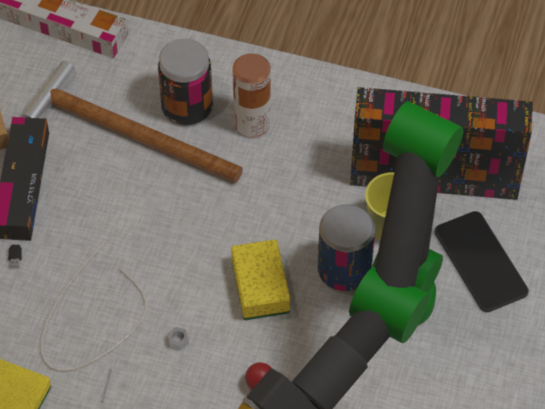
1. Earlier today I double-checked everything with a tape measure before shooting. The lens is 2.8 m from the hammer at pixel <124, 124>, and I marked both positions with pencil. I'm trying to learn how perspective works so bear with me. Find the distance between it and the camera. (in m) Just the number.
2.8
